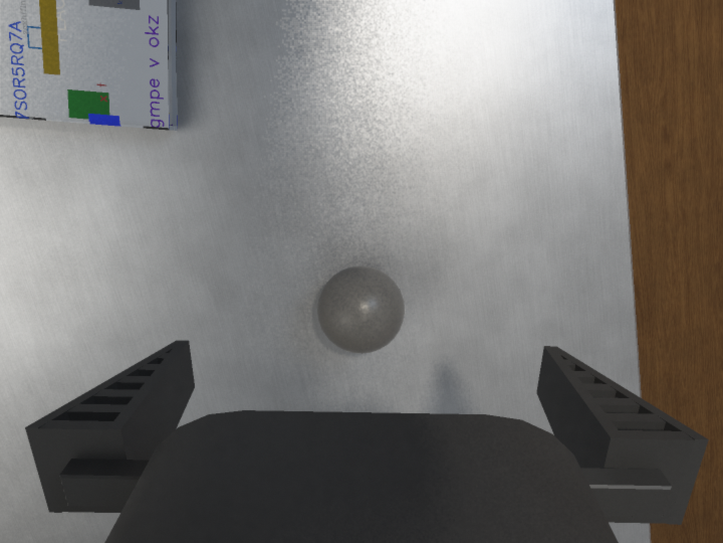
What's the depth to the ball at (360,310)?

Approximately 238 mm

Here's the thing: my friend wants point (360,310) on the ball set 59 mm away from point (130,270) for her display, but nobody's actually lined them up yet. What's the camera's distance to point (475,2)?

Approximately 248 mm

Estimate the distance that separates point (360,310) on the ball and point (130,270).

Approximately 123 mm

